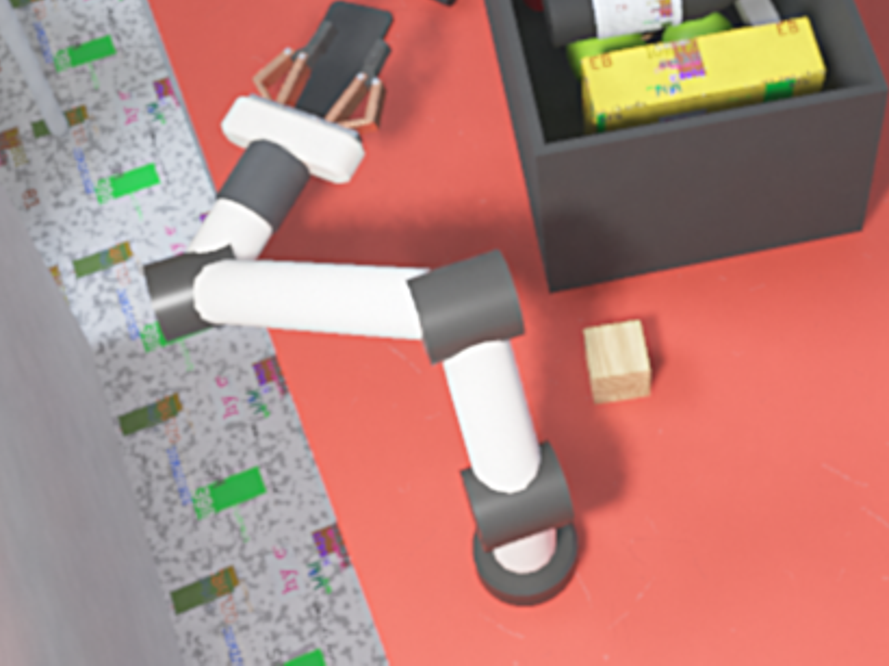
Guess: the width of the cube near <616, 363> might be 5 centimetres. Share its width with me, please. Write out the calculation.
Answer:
Depth ≈ 145.1 cm
Edges: (588, 367), (645, 357)
Size in pixels = sqrt((645 - 588)^2 + (367 - 357)^2) = 58 px
Focal length ≈ 1690 px
Actual size = depth * size in pixels / focal length = 145.1 * 58 / 1690 = 5.0 cm
